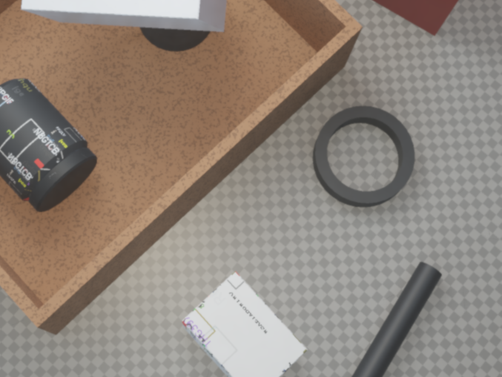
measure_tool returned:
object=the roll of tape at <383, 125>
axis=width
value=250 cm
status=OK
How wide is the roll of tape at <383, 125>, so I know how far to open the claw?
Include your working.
250 cm can't be right, so I'll go by the picture.
Distance from the camera ≈ 101.4 cm
Edge pixels: (327, 120), (398, 191)
Size in the image = √((398 − 327)² + (191 − 120)²) = 100 px
Focal length ≈ 1020 px
True size = distance from the camera × size in the image / focal length = 101.4 × 100 / 1020 = 9.9 cm
